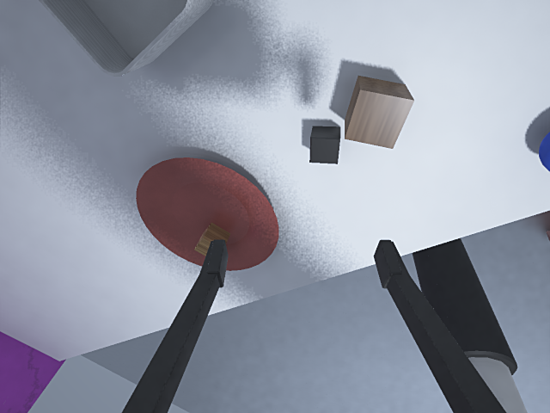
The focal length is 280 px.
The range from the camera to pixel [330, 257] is 33.2 centimetres.
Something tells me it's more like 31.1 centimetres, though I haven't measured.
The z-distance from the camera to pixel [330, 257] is 33.2 centimetres.
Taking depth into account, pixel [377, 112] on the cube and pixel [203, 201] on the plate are 19.8 centimetres apart.
